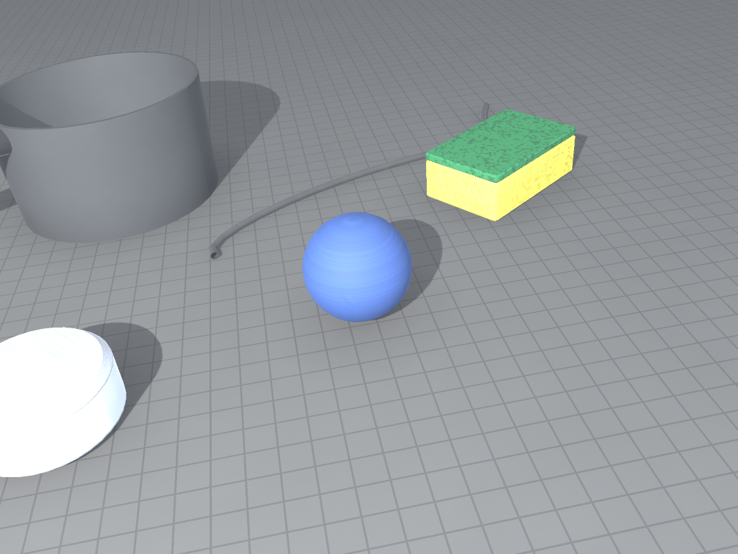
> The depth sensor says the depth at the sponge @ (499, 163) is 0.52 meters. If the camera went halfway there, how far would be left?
0.26 meters
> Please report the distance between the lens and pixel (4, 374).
About 0.373 meters
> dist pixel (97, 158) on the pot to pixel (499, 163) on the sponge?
About 0.29 meters
